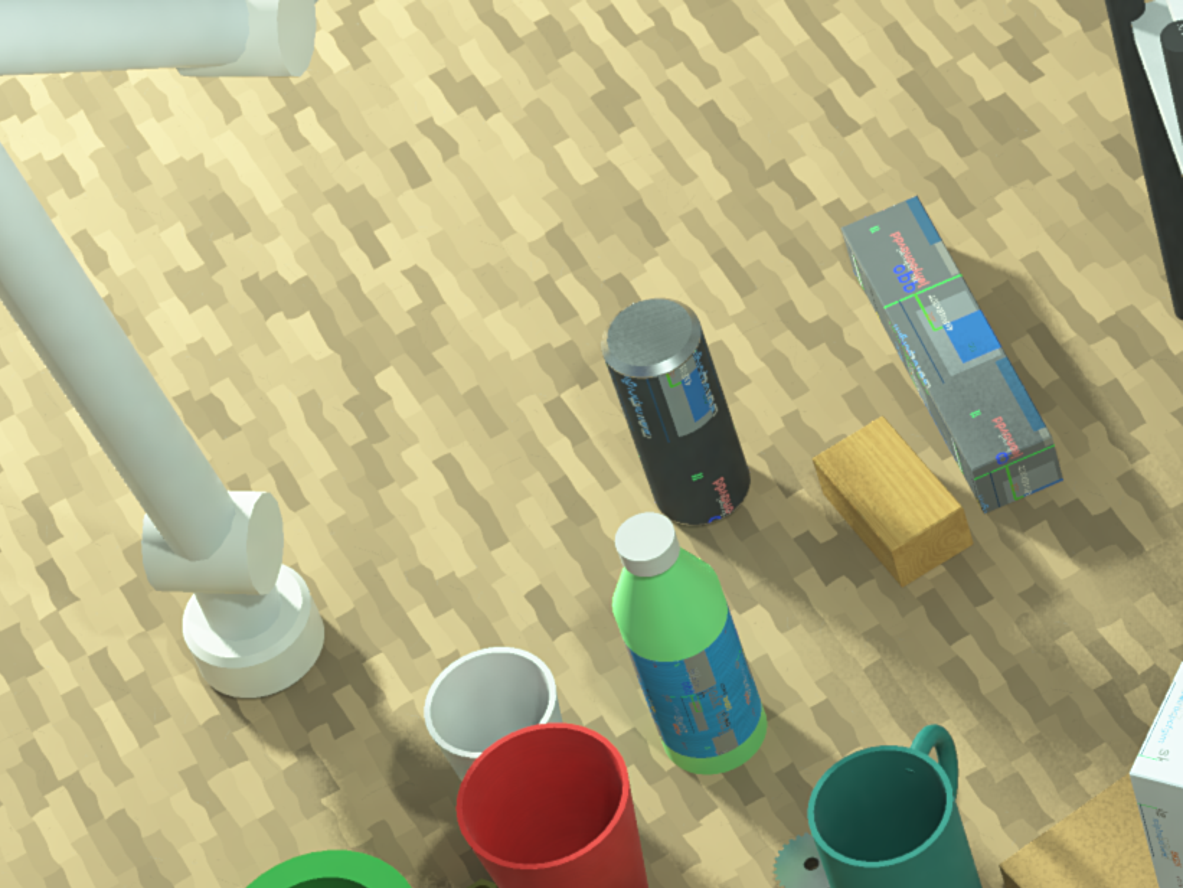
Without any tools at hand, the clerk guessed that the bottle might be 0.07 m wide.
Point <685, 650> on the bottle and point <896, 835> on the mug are 0.14 m apart.
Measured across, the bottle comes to 0.05 m.
